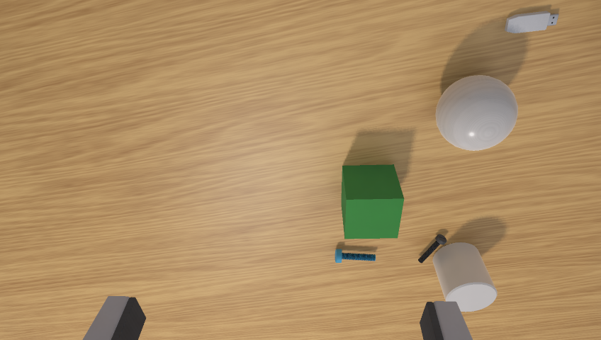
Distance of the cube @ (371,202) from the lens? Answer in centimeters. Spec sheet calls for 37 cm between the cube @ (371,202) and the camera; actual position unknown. 32 cm
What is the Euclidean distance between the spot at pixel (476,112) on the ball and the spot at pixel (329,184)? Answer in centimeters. 15 cm
